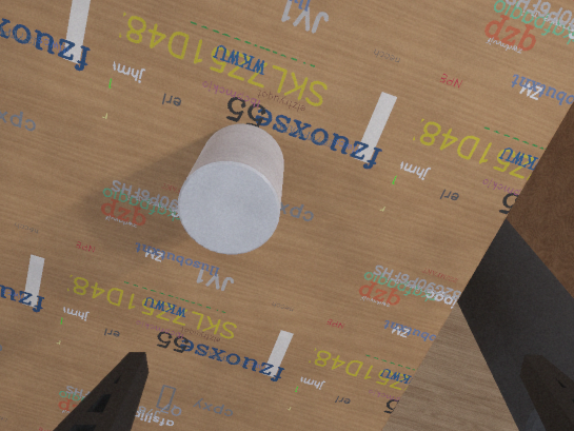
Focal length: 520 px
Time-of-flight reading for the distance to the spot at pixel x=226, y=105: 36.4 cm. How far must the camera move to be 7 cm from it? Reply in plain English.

That would be 29.4 cm.

